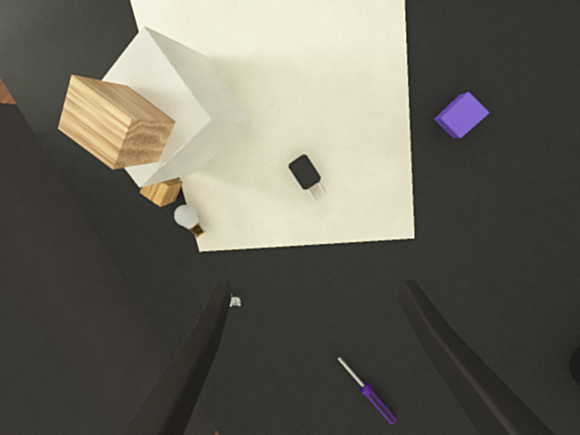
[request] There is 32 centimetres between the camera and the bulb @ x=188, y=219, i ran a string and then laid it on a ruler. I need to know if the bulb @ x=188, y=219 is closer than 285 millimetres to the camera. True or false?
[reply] False
